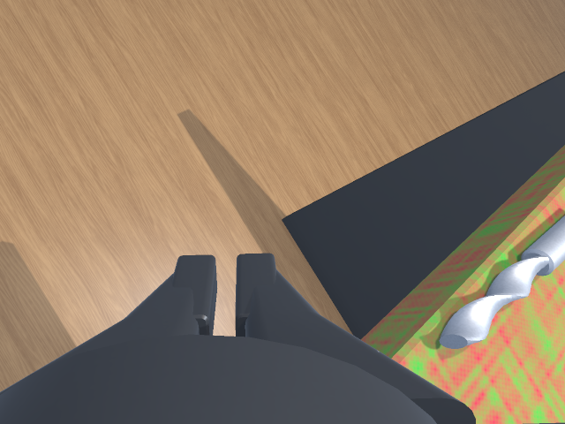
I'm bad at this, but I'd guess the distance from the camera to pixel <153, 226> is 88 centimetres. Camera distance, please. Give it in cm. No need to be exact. 100 centimetres
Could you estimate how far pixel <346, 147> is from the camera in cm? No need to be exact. 134 centimetres
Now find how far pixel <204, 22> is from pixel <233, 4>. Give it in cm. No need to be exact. 13 centimetres
